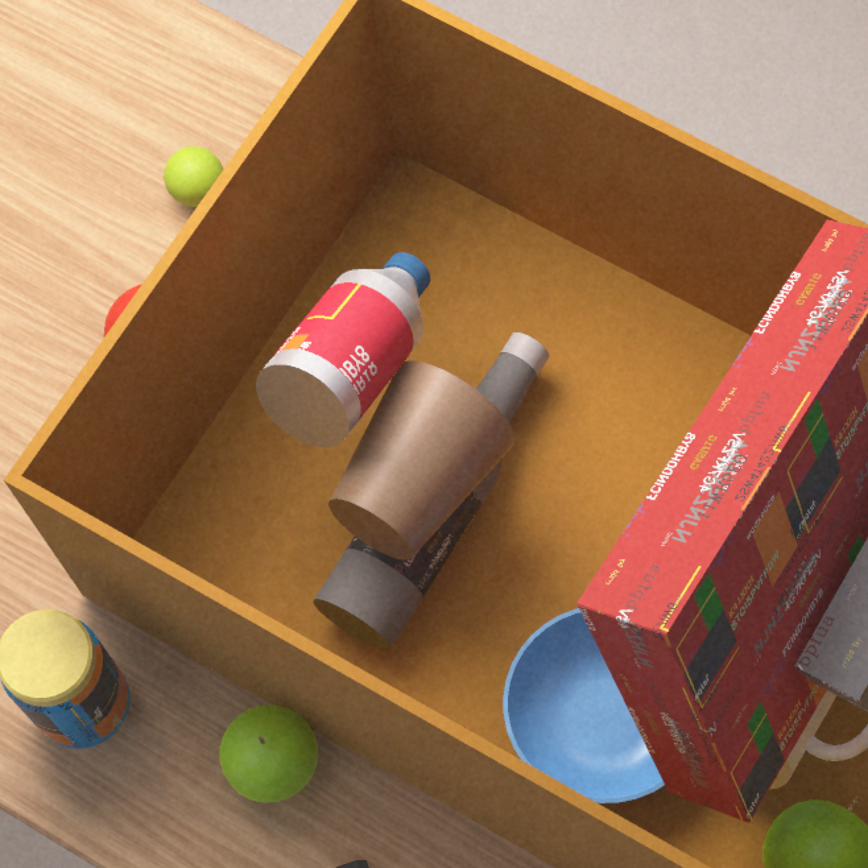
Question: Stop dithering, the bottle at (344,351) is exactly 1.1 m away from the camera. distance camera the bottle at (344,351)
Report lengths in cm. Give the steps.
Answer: Depth = 110.0 cm, as given
No estimate is needed, so the answer is 110.0 cm.
